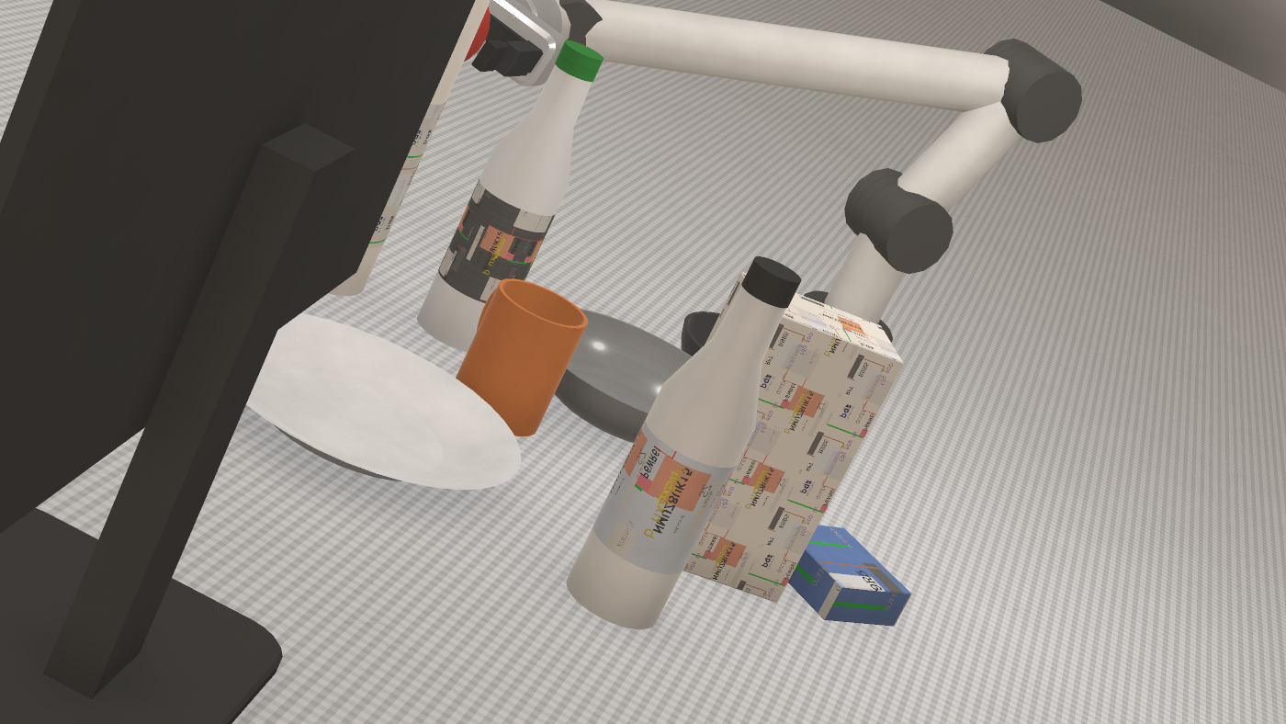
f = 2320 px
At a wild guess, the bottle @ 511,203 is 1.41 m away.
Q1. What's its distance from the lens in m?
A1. 1.63

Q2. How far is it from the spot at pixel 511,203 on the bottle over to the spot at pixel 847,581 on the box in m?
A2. 0.36

